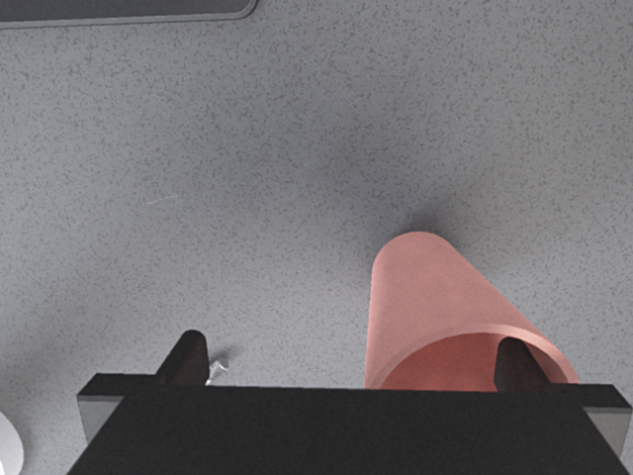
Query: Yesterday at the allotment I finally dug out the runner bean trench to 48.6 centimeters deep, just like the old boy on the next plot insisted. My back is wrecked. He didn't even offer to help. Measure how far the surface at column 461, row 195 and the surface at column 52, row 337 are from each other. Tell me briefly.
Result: Close to 24 centimeters.
